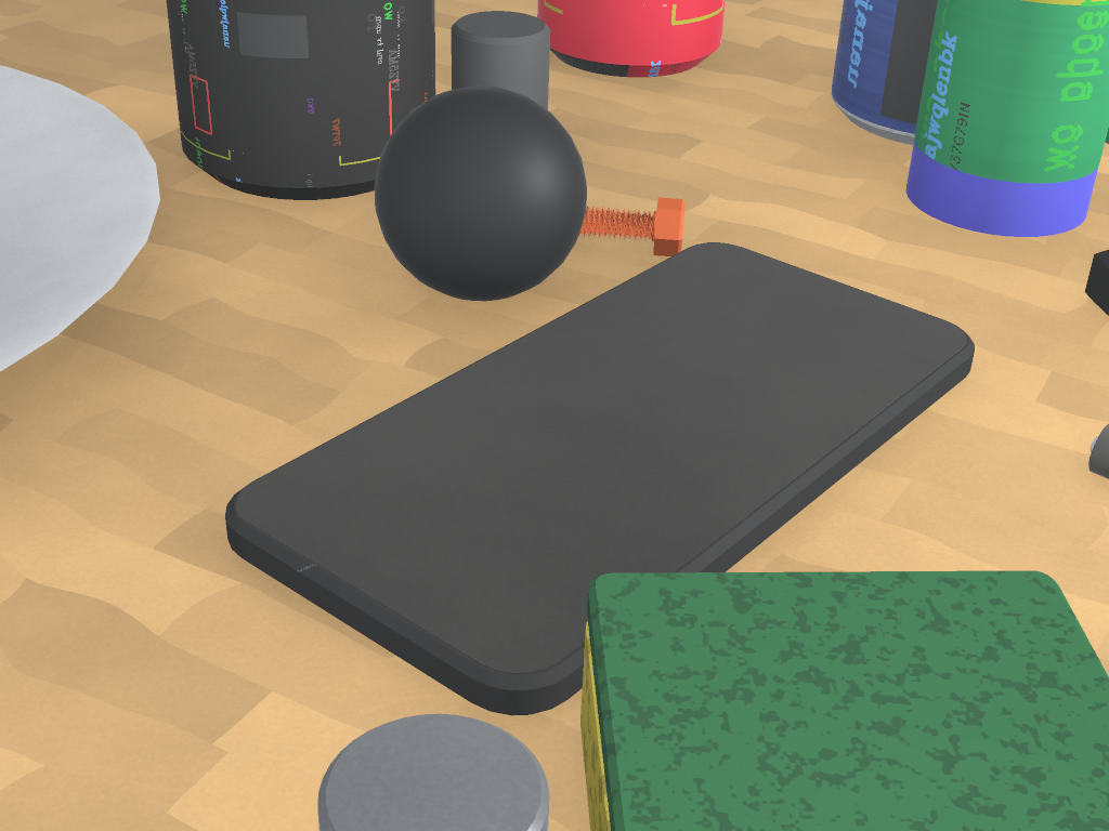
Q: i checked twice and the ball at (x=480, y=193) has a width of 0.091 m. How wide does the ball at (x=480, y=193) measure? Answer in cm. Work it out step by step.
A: Physical size ~ 9.1 cm (from the question)
So the width is 9.1 cm.
